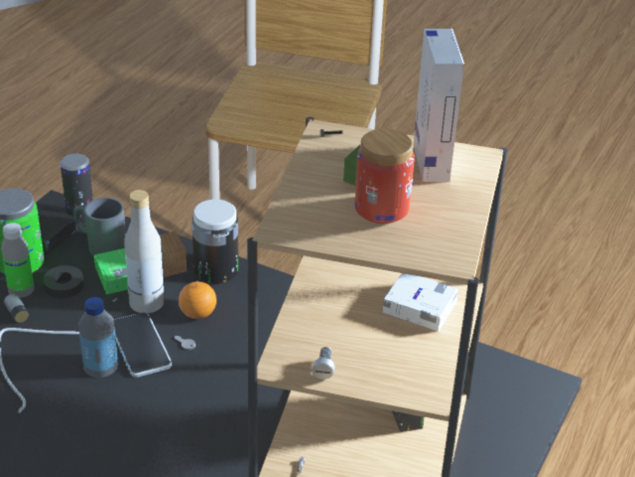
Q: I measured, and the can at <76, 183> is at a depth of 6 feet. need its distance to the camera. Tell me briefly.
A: That's 6 feet.
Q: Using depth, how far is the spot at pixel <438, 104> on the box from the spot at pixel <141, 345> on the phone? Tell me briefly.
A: Straight line: 2 feet.
